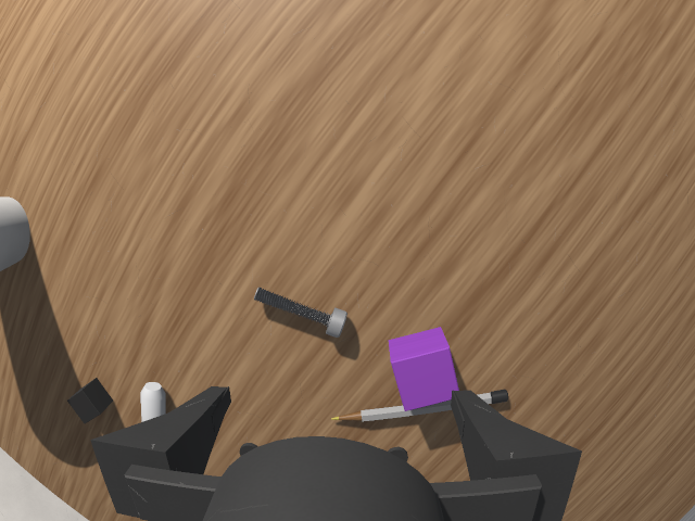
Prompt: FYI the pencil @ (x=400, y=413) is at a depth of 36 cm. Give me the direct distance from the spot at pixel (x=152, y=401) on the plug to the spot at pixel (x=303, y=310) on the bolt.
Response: 16.3 cm

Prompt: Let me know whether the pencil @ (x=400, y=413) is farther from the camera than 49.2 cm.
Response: no

